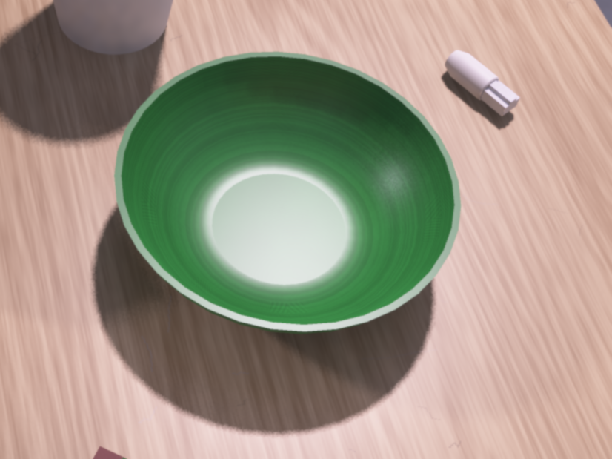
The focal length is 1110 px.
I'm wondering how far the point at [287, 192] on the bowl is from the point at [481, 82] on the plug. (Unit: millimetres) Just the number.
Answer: 123
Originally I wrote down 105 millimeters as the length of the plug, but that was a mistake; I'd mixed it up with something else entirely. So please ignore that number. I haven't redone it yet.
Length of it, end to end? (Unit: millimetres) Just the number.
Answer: 43
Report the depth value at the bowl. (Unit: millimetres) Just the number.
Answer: 525
